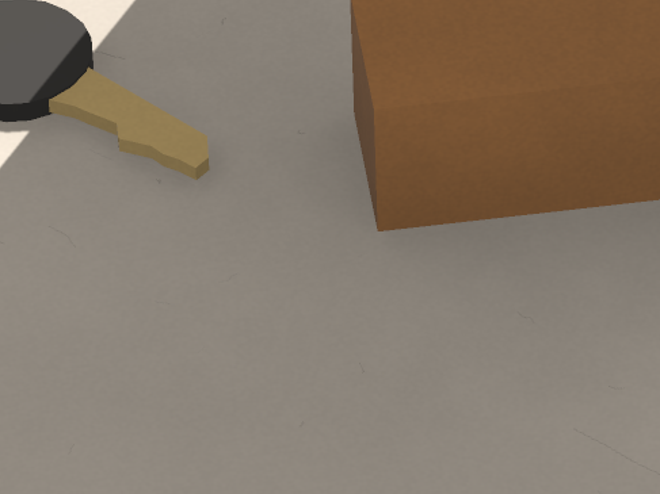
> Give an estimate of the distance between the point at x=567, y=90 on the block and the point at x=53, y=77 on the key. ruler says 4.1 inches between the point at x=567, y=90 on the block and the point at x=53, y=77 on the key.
4.1 inches
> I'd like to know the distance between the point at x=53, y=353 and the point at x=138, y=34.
Roughly 3.4 inches
